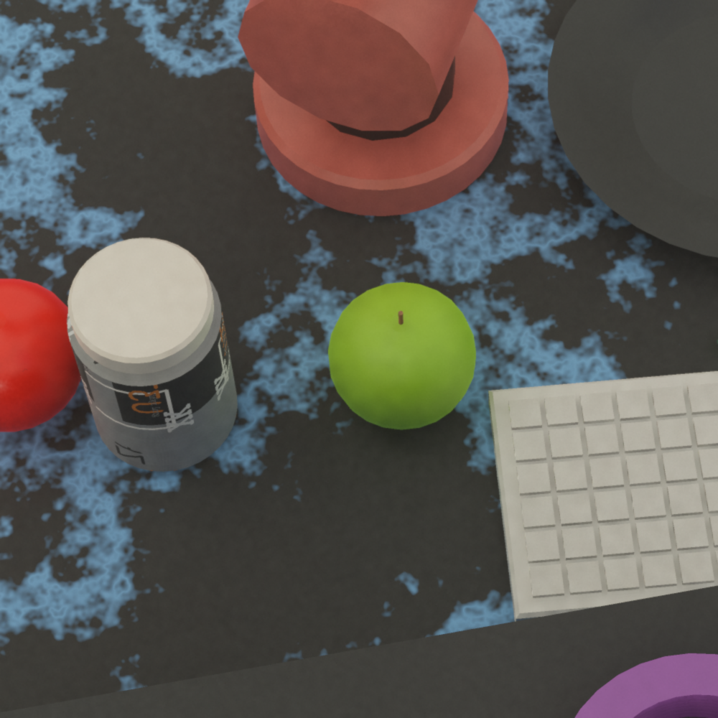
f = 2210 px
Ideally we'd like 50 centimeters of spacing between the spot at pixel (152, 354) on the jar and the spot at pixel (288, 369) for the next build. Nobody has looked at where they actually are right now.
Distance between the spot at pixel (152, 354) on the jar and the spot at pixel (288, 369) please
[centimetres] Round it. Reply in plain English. It comes to 15 centimeters.
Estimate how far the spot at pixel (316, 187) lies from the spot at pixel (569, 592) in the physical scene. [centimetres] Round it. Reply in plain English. The distance is about 27 centimeters.
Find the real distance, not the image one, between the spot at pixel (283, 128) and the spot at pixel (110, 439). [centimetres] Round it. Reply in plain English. ~21 centimeters
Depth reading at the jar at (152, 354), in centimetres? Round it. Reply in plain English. Estimated at 107 centimeters.
